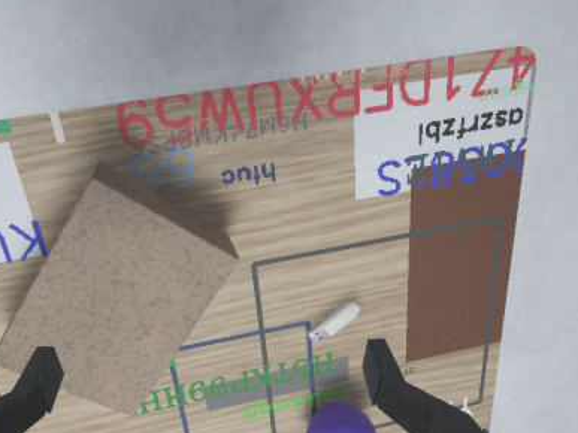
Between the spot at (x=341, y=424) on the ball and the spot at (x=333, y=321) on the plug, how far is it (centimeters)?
7.3 centimeters
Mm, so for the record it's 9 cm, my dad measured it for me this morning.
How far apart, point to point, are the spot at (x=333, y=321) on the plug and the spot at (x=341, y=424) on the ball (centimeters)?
9 centimeters
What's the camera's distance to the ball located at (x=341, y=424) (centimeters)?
40.4 centimeters
